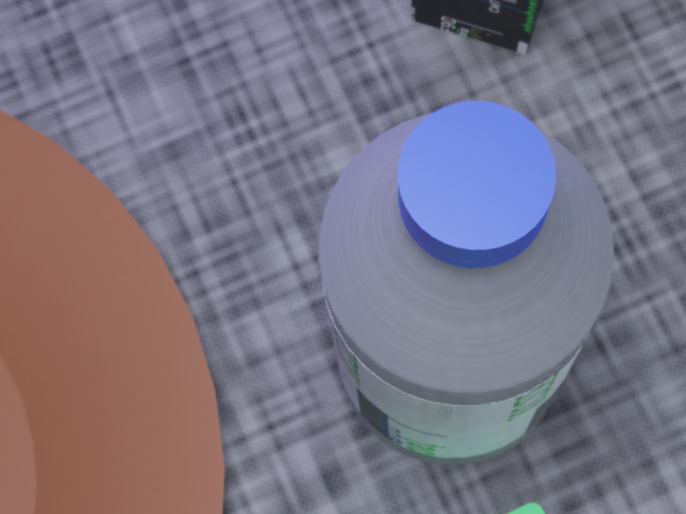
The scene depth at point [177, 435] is 0.417 m.
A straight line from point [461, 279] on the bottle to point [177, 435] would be 0.148 m long.
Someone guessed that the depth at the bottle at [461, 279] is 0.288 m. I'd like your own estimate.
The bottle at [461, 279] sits 0.296 m from the camera.
